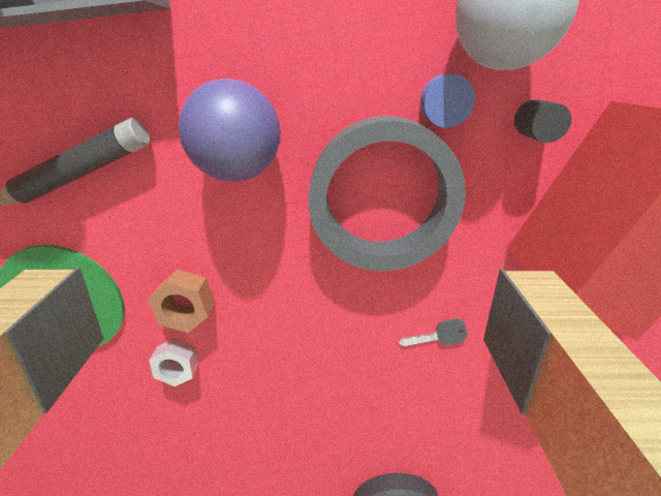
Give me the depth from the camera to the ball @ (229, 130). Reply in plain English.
It's roughly 0.202 metres from the lens.
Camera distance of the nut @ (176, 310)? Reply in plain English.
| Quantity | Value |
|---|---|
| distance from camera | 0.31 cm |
0.31 cm can't be right. It looks like about 0.306 metres.
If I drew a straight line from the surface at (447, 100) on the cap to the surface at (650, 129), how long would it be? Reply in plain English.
approx 0.105 metres
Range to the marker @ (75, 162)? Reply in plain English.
Somewhere near 0.249 metres.
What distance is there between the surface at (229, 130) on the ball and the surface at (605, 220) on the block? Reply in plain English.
Just about 0.204 metres.
